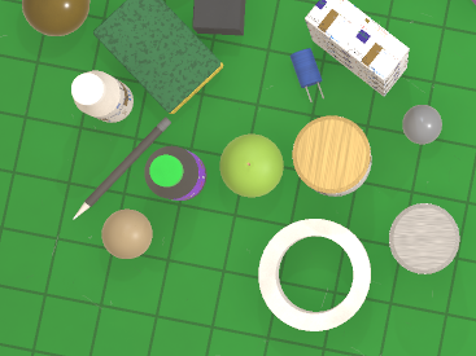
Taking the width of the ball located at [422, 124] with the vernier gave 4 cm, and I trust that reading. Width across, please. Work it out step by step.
Real size ≈ 4.0 cm (given)
So the width is 4.0 cm.
